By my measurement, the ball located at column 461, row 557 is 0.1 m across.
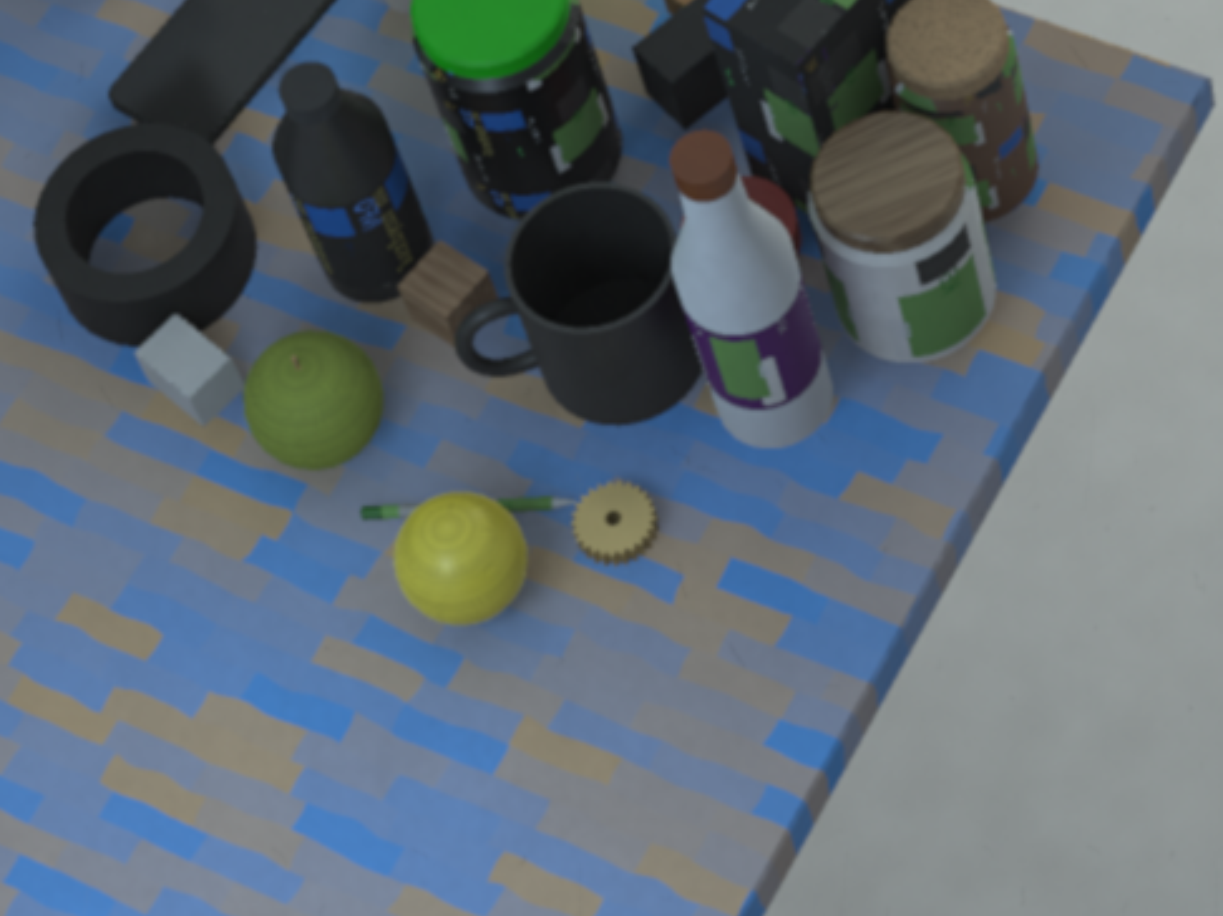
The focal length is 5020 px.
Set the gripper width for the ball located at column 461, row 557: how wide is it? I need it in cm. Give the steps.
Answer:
True span = 10.0 cm (given)
Answer: 10.0 cm
